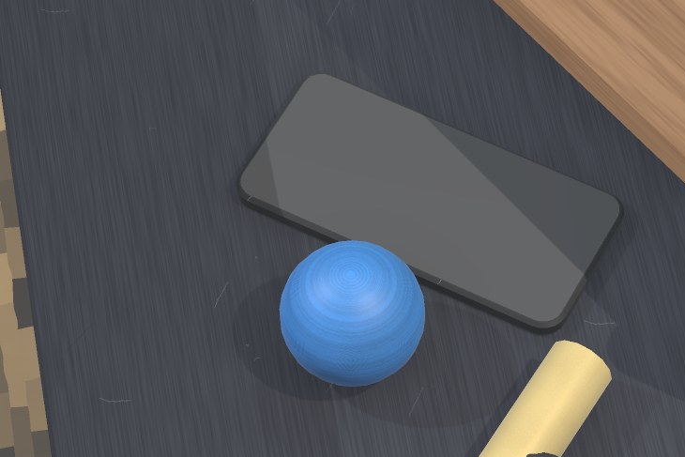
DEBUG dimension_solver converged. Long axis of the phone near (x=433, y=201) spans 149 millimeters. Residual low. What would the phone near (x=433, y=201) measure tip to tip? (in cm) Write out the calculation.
Physical size = 14.9 cm, as given
There's nothing to calculate: the length is 14.9 cm.
